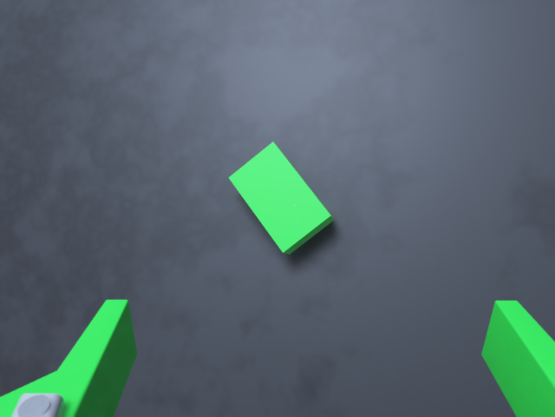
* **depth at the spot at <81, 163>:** 252 mm
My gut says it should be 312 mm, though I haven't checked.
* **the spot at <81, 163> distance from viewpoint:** 252 mm
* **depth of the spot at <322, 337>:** 208 mm
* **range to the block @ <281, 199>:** 208 mm
